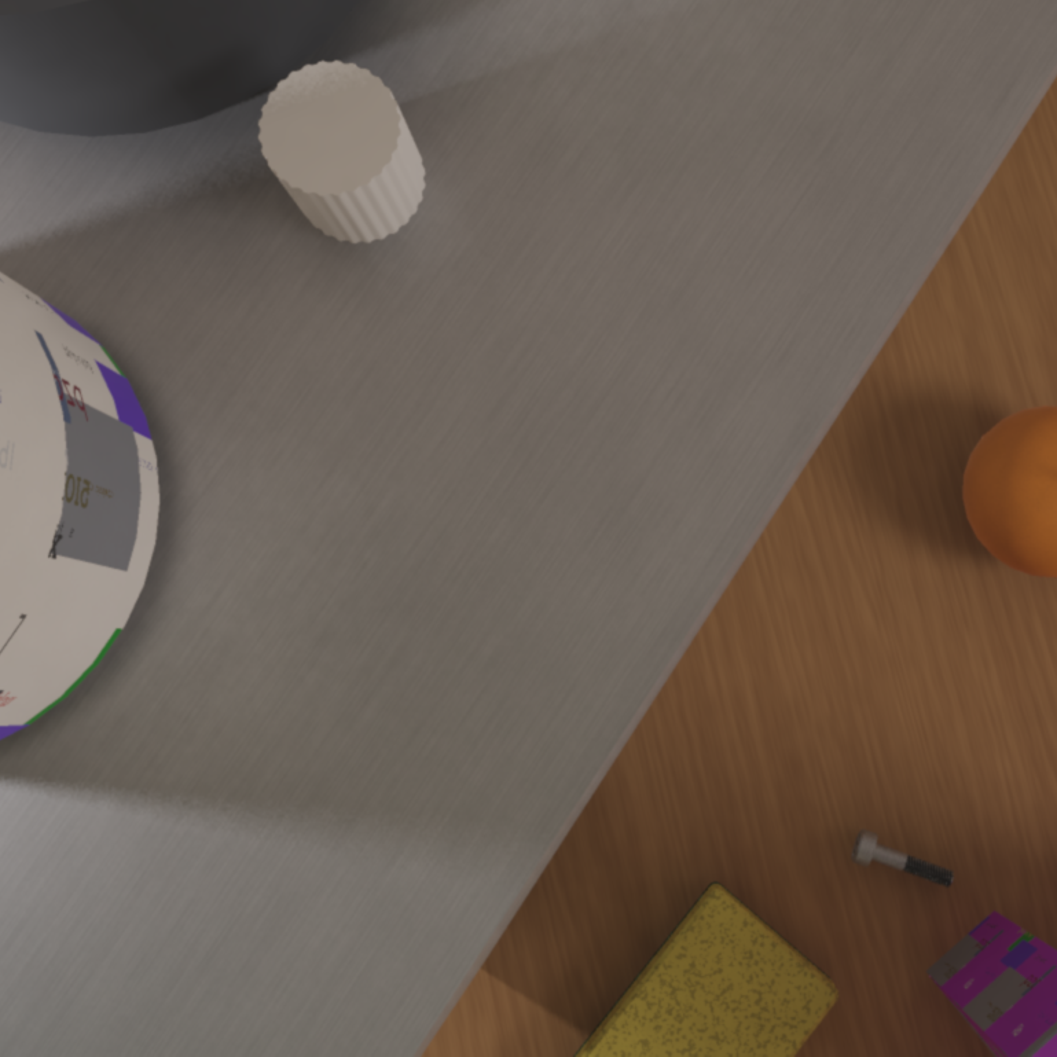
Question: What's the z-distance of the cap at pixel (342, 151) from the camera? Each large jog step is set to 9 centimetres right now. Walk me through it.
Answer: Physical span ≈ 3.2 cm
Edge pixels: (301, 71), (384, 237)
Span in pixels = sqrt((384 - 301)^2 + (237 - 71)^2) = 186 px
Focal length ≈ 1460 px
Depth = focal length * physical span / span in pixels = 1460 * 3.2 / 186 = 25.1 cm
